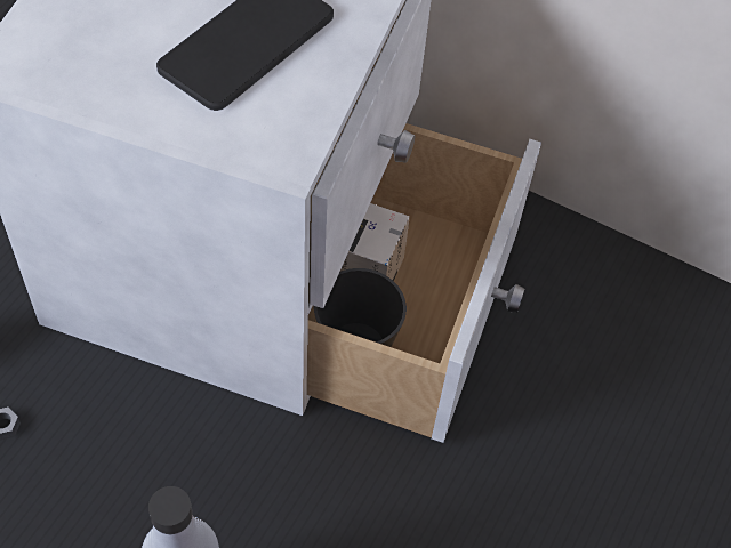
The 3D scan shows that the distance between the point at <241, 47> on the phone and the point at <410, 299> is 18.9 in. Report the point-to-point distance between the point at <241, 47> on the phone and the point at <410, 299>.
18.9 in.

